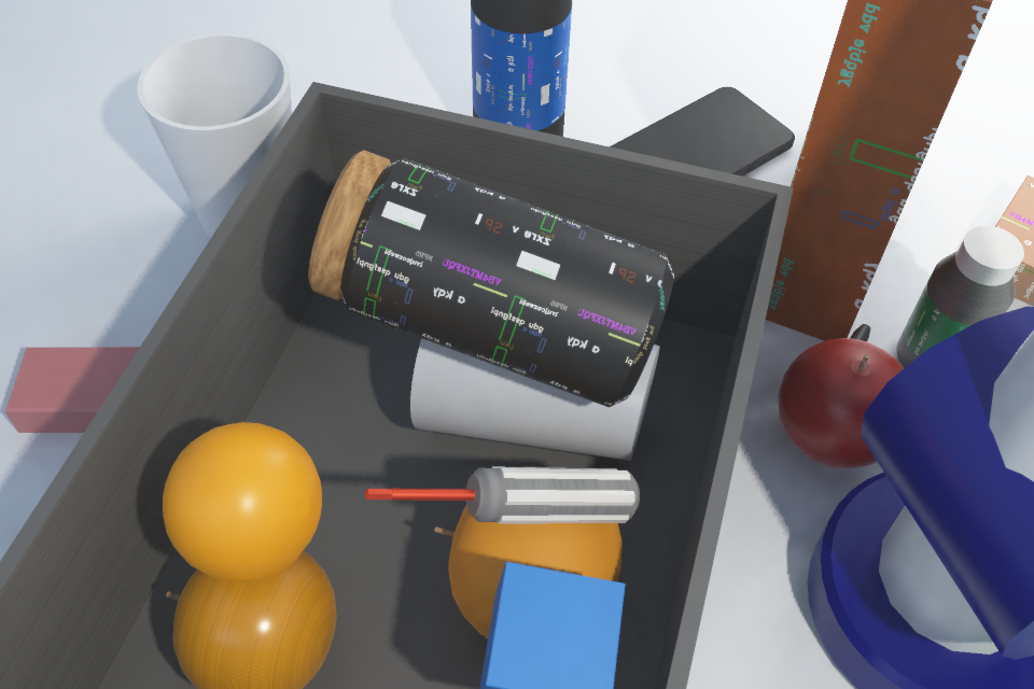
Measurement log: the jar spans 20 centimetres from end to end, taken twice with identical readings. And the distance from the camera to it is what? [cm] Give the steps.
Physical size ≈ 20.0 cm (from the question)
Endpoints: (322, 214), (656, 337)
Size in the image = √((656 - 322)² + (337 - 214)²) = 356 px
Focal length ≈ 1070 px
Depth = focal length × physical size / size in the image = 1070 × 20.0 / 356 = 60.1 cm
